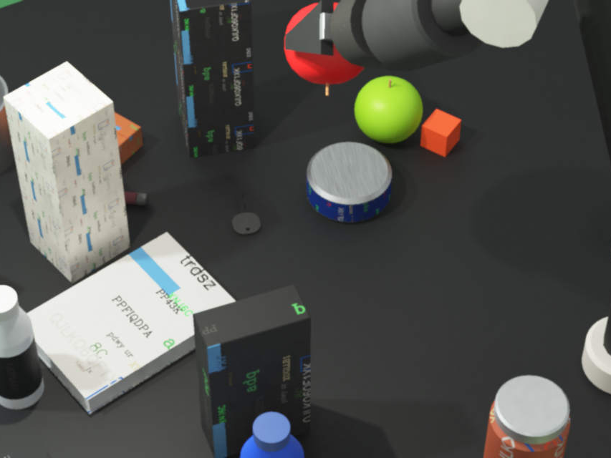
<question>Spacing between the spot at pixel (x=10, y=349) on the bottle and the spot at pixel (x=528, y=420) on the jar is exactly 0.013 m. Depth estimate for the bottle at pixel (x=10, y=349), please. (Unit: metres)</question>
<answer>1.5 m or so.</answer>
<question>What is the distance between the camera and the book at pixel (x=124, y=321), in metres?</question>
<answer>Estimated at 1.6 m.</answer>
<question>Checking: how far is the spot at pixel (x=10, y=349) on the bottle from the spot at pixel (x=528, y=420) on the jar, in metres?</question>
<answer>I think there's been a mix-up: it looks like 0.5 m, not 0.013 m.</answer>
